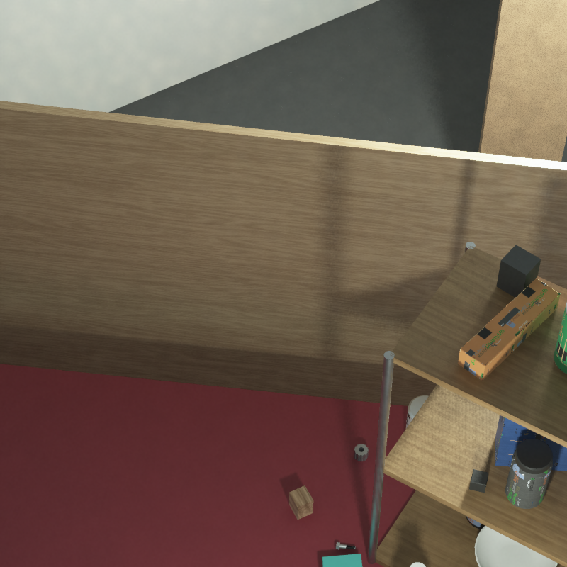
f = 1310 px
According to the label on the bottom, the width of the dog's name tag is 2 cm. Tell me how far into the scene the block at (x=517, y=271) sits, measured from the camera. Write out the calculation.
Real size ≈ 5.5 cm
Endpoints: (500, 262), (532, 281)
Size in the image = √((532 − 500)² + (281 − 262)²) = 37 px
Distance = focal length × real size / size in the image = 1310 × 5.5 / 37 = 194.7 cm
